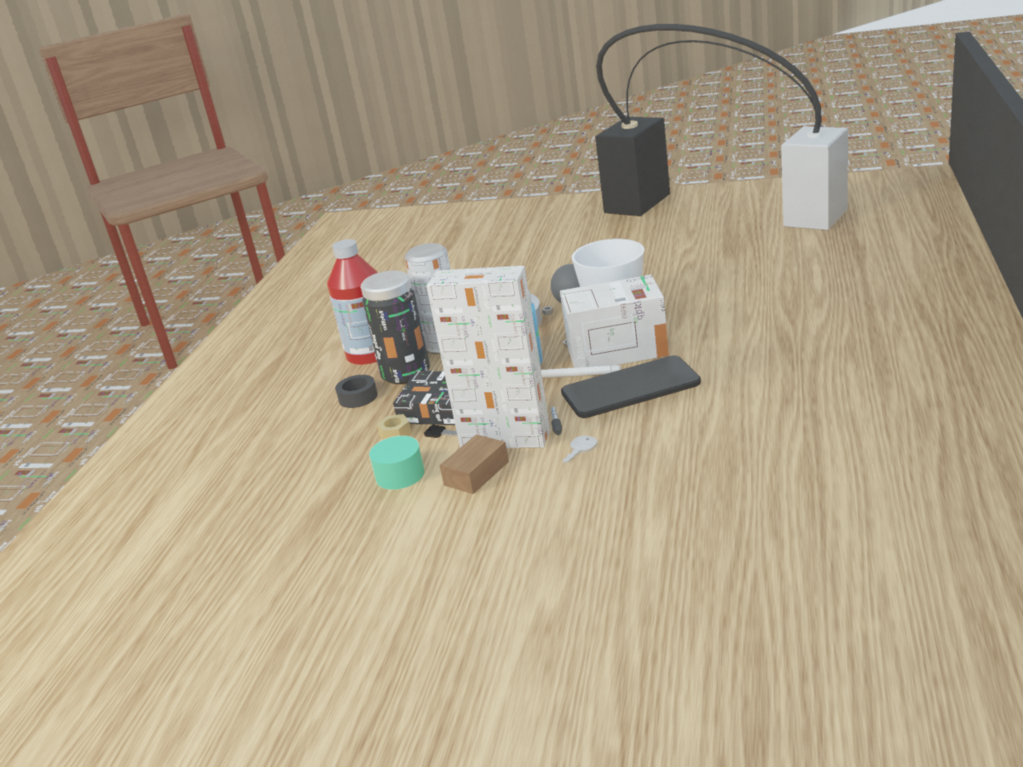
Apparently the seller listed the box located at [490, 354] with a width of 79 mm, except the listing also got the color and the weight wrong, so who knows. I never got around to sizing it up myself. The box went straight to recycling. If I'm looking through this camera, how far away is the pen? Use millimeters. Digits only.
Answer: 1227
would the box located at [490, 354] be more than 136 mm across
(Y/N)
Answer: N.
